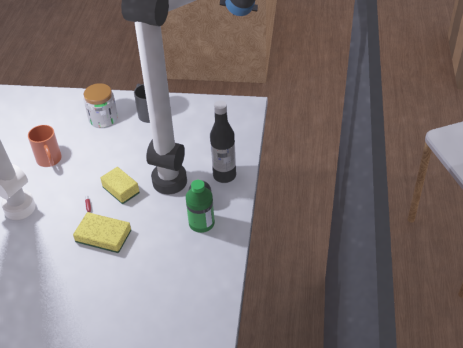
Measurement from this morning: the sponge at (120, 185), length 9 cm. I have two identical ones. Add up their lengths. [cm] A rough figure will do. Going by the figure you gave, it's 18 cm.
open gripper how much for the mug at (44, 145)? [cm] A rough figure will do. 6 cm
